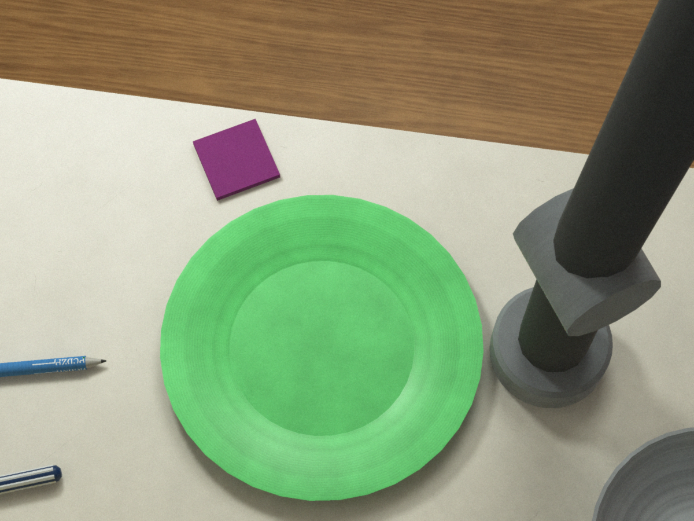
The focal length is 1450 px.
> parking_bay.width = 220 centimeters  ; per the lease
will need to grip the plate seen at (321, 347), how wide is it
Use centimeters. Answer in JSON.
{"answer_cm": 26.2}
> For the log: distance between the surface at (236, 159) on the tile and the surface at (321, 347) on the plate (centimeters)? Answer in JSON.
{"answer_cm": 18.6}
